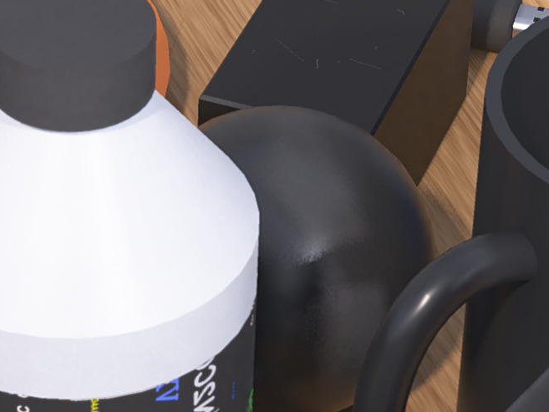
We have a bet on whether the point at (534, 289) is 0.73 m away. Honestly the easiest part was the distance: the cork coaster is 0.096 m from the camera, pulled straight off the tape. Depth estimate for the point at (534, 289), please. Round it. About 0.66 m.
